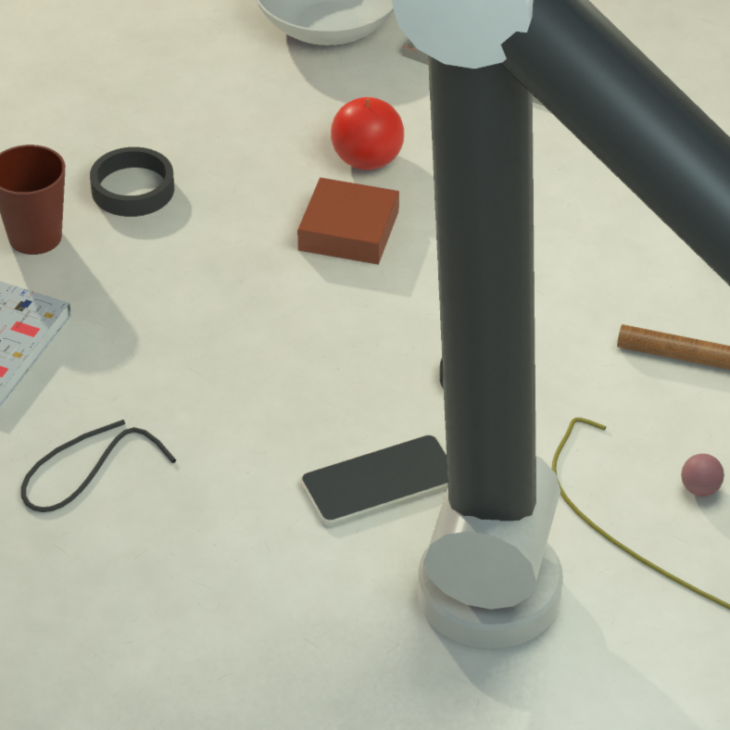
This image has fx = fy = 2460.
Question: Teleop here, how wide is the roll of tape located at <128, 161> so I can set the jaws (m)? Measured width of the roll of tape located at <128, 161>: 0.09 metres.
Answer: 0.09 metres

